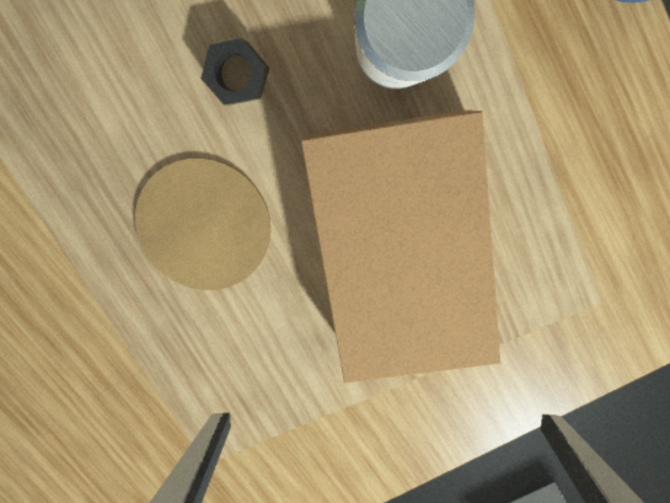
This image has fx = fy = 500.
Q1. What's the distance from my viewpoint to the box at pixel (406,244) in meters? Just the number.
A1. 0.328

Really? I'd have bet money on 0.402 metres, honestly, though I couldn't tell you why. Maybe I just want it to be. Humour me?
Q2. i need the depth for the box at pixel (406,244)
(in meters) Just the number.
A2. 0.328

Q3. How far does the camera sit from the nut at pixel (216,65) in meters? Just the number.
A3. 0.339

